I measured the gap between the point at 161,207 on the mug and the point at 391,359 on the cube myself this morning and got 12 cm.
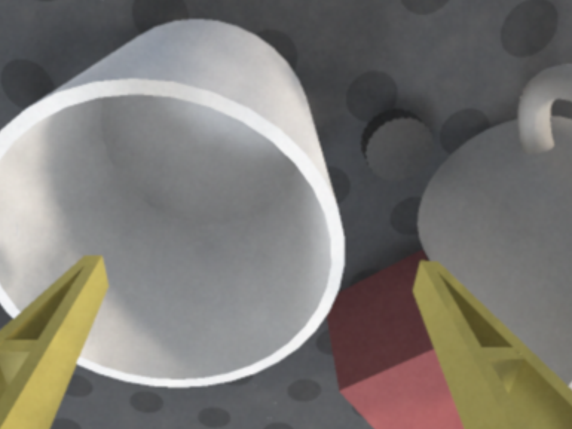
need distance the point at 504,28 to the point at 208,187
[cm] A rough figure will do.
approximately 13 cm
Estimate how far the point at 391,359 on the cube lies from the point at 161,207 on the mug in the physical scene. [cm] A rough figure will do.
12 cm
